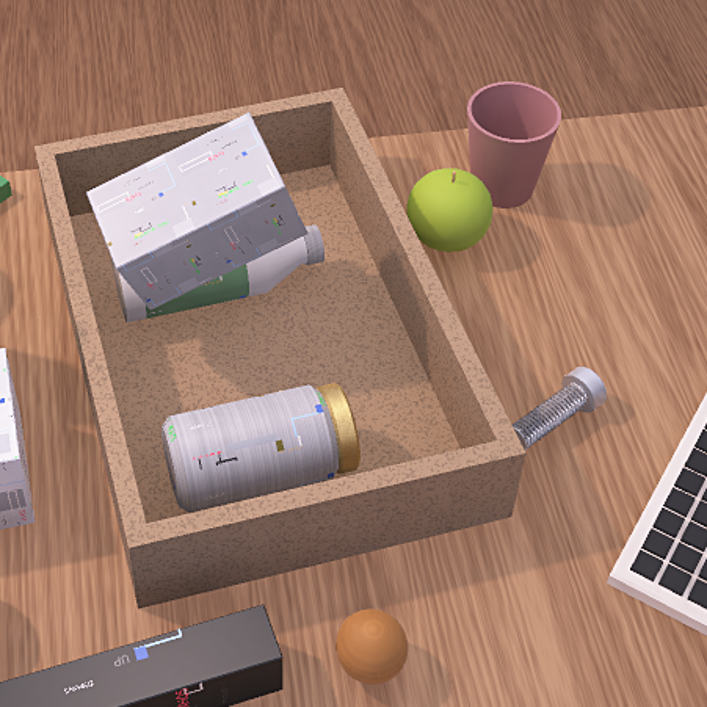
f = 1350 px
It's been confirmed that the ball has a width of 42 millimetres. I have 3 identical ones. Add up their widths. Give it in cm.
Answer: 12.6 cm
